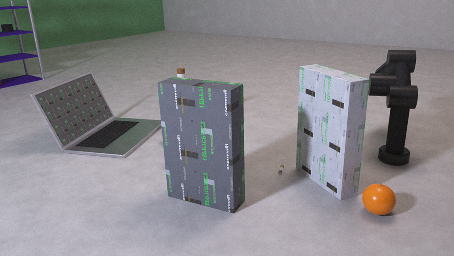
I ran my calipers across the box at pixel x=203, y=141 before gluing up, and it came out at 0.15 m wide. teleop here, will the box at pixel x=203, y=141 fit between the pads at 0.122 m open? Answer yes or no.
No
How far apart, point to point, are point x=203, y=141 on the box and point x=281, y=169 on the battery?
0.233 m
